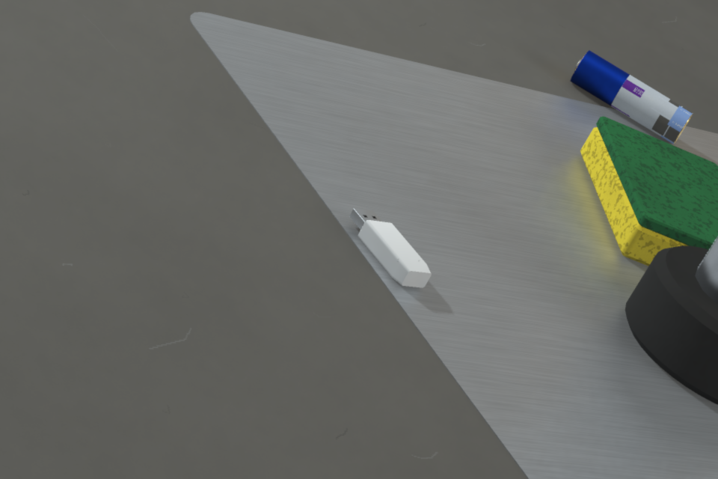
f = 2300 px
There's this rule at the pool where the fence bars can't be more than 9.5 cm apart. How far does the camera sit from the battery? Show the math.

Real span: about 7.1 cm
Endpoints: (577, 64), (683, 128)
Apparent span = sqrt((683 - 577)^2 + (128 - 64)^2) = 124 px
Distance = focal length * real span / apparent span = 2300 * 7.1 / 124 = 131.7 cm
